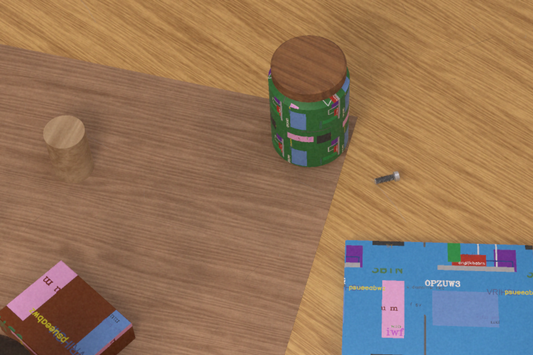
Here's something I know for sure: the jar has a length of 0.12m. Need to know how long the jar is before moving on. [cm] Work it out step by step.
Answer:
Actual size ≈ 12.0 cm, as given
So the length is 12.0 cm.
